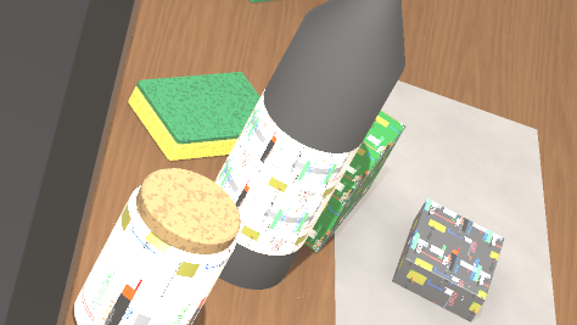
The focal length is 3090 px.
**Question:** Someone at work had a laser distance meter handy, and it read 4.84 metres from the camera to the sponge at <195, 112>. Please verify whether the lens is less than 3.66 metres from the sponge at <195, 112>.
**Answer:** Nope

